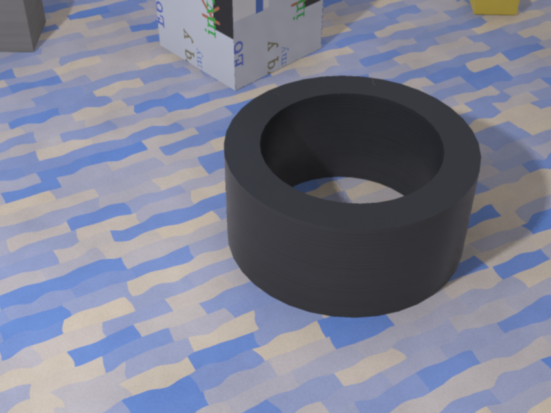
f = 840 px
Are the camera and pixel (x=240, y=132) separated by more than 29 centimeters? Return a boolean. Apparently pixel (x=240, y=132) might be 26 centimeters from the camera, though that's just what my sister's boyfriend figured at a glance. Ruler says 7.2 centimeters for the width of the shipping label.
true

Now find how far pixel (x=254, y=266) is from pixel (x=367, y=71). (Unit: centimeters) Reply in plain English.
Approximately 18 centimeters.

